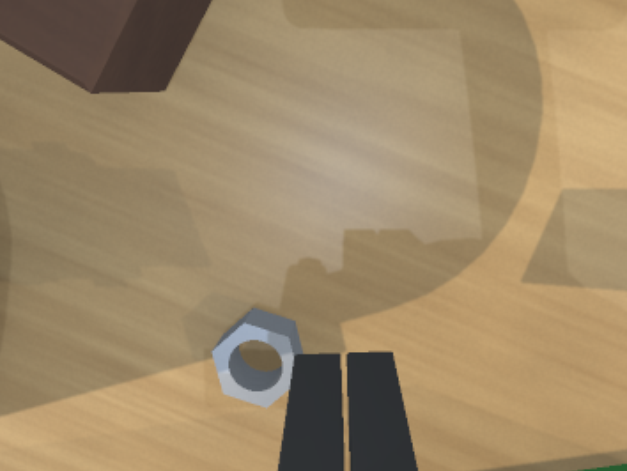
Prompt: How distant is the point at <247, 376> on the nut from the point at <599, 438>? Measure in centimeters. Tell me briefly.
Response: About 7.5 centimetres apart.

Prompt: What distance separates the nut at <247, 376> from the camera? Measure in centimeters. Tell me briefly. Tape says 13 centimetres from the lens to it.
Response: You said it's 13 centimetres.

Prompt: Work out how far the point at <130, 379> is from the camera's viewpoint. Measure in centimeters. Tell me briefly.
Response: 13.8 centimetres from the camera.

